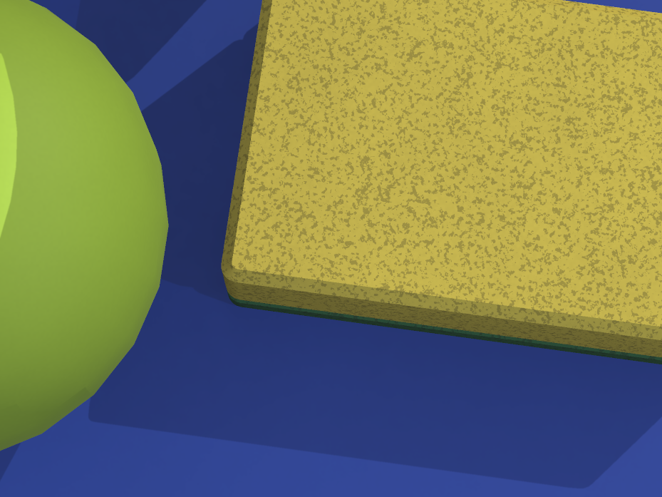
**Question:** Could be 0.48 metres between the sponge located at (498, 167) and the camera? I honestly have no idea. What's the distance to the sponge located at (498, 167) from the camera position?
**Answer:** 0.372 metres.

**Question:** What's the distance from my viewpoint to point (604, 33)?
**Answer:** 0.377 metres.

